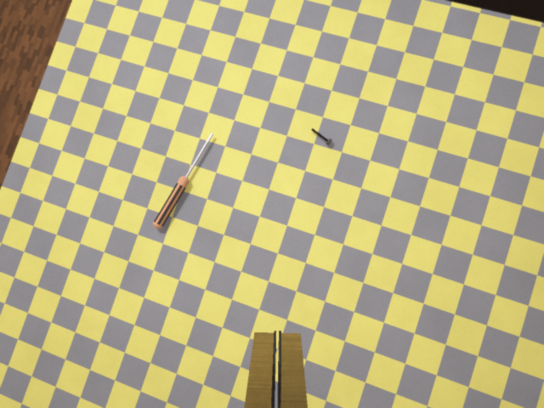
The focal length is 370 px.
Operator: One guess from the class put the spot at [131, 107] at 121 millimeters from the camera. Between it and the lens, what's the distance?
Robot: Roughly 433 millimeters.
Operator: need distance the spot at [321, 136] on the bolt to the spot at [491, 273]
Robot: Roughly 219 millimeters.
